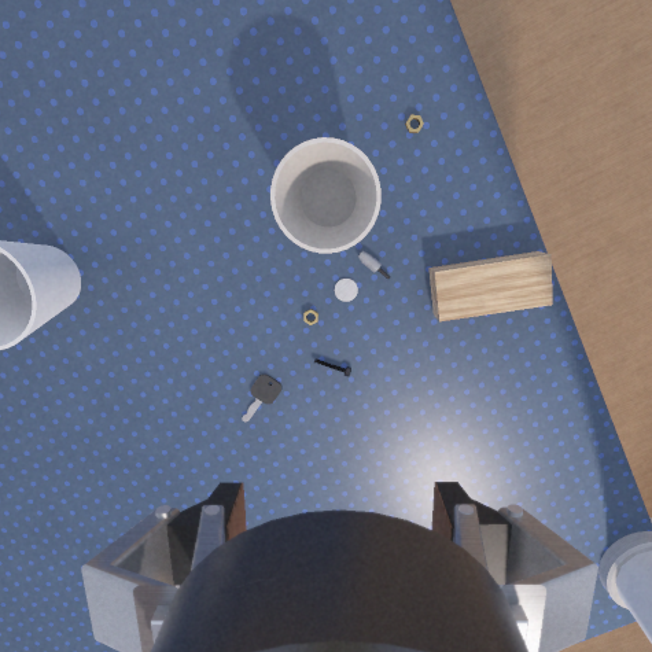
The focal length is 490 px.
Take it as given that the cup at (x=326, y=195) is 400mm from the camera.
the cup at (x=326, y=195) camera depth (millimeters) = 400
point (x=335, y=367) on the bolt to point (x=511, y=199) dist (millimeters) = 202
